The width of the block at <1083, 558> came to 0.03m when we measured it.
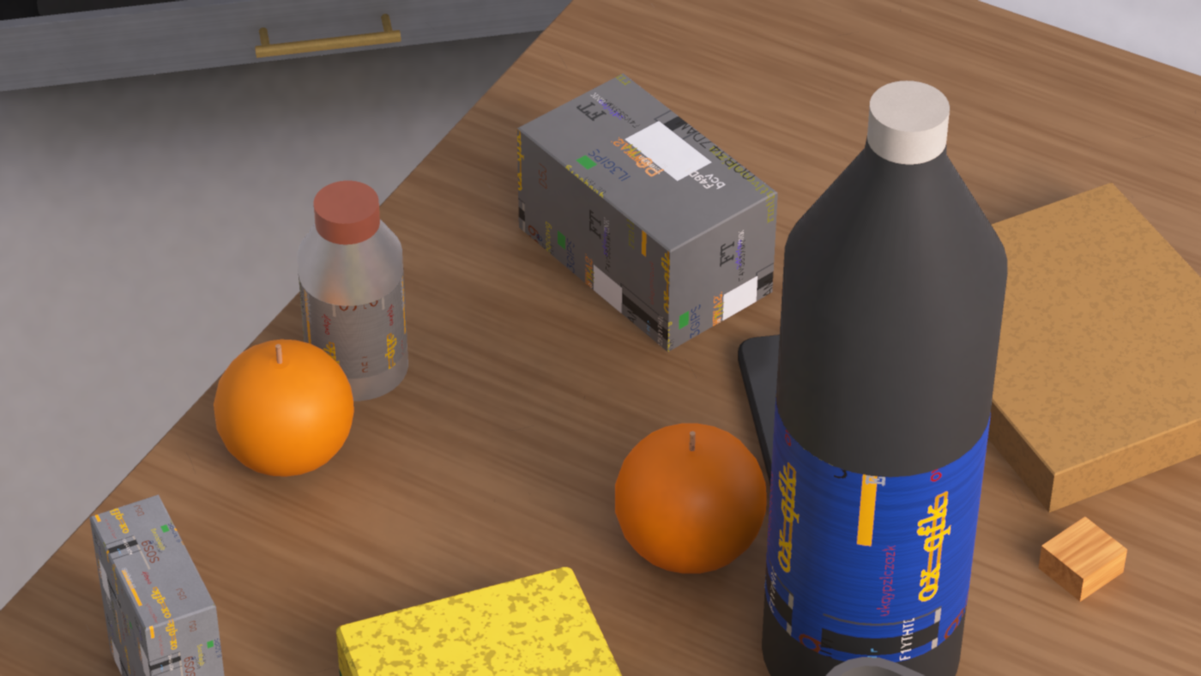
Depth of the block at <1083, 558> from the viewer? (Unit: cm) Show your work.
True size = 3.0 cm (from the question)
Edges: (1055, 537), (1109, 580)
Apparent size = √((1109 − 1055)² + (580 − 537)²) = 69 px
Focal length ≈ 3220 px
Depth = focal length × true size / apparent size = 3220 × 3.0 / 69 = 140.0 cm
